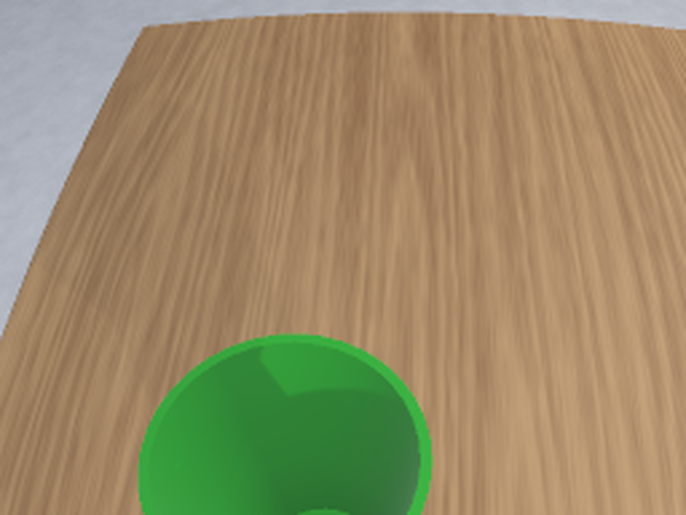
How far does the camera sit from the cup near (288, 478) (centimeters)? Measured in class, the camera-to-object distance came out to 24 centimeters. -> 24
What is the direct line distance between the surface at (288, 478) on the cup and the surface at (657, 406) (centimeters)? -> 16.2
